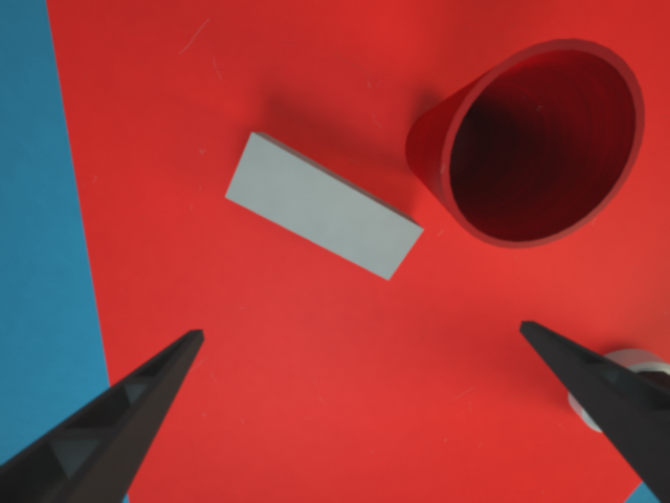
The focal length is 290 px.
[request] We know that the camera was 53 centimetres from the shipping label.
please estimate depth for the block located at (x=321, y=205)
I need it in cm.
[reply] 18.3 centimetres
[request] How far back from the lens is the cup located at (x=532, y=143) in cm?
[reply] 15 centimetres
